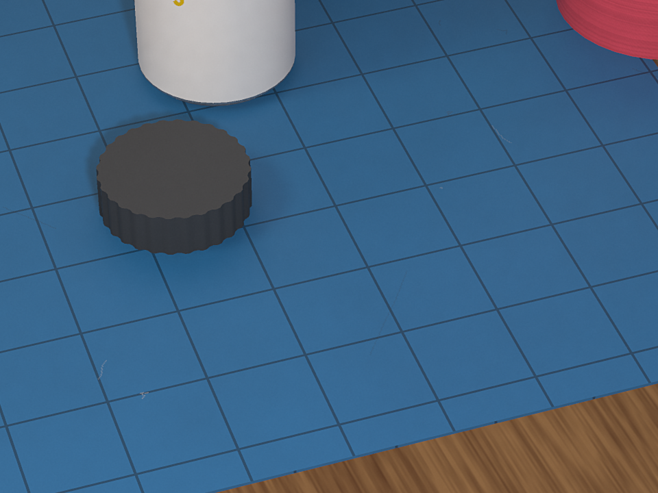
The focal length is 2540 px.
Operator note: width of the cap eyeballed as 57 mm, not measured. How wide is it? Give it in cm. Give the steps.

Distance: about 98.5 cm
Edges: (97, 191), (251, 182)
Apparent size = sqrt((251 - 97)^2 + (191 - 182)^2) = 154 px
Physical size = distance * apparent size / focal length = 98.5 * 154 / 2540 = 6.0 cm
